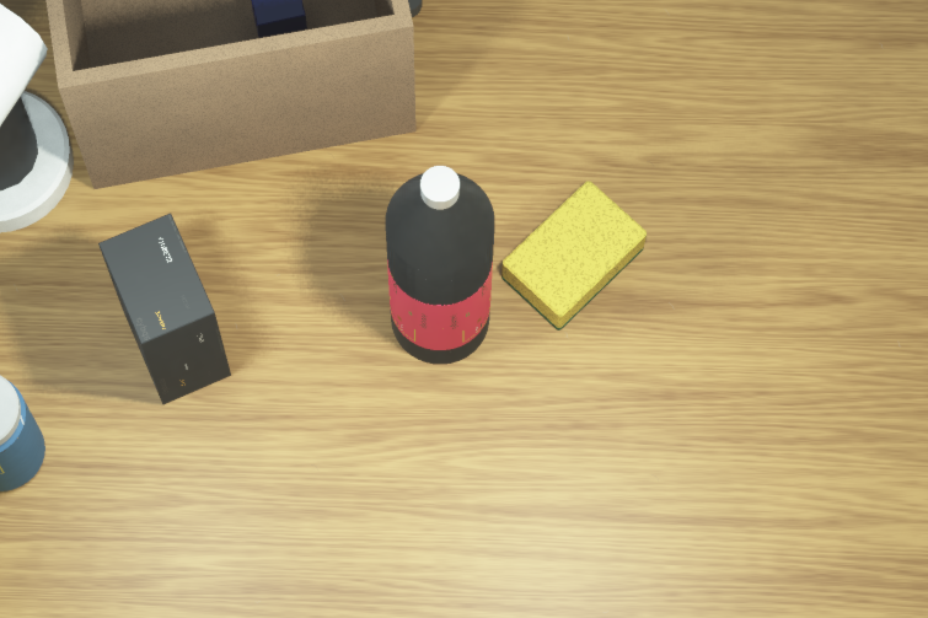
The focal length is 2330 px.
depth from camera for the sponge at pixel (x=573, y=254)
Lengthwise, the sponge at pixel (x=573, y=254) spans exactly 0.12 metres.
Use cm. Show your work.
Real size ≈ 12.0 cm (from the question)
Endpoints: (526, 301), (619, 208)
Size in the image = √((619 - 526)² + (301 - 208)²) = 132 px
Distance = focal length · real size / size in the image = 2330 · 12.0 / 132 = 211.8 cm
